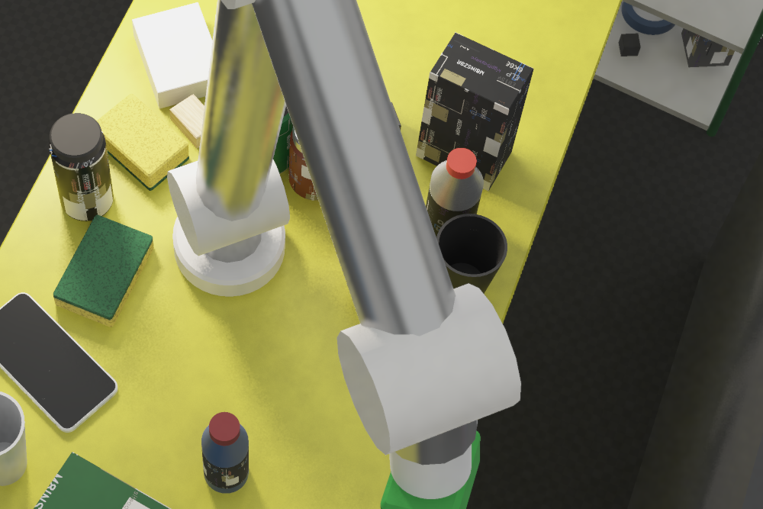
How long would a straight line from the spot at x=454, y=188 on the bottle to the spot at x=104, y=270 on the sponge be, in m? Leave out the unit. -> 0.38
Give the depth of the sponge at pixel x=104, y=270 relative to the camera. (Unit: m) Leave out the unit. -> 1.81
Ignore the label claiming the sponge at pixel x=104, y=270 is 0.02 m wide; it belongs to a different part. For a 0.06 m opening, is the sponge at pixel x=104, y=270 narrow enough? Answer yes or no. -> No.
